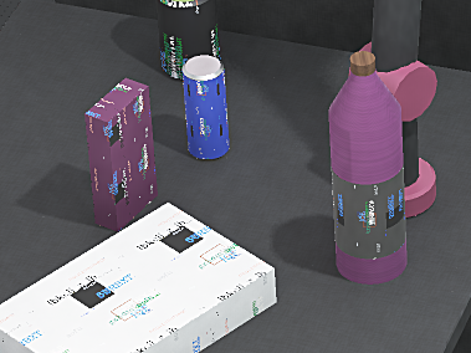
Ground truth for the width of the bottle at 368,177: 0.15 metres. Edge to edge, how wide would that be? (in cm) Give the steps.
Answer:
Real size = 15.0 cm (given)
So the width is 15.0 cm.
